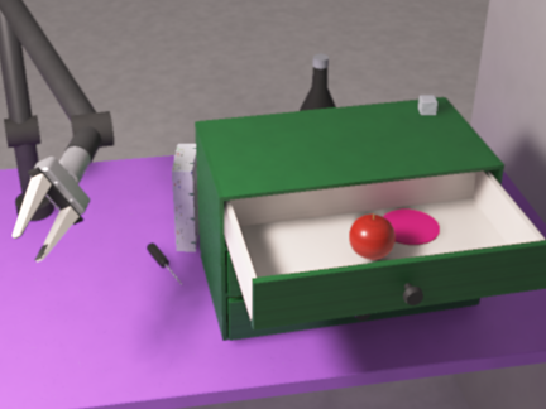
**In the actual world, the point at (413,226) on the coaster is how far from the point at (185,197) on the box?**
0.43 meters

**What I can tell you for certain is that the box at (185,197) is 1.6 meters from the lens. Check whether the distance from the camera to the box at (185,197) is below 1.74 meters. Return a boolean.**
true

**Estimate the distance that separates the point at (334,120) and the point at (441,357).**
0.43 meters

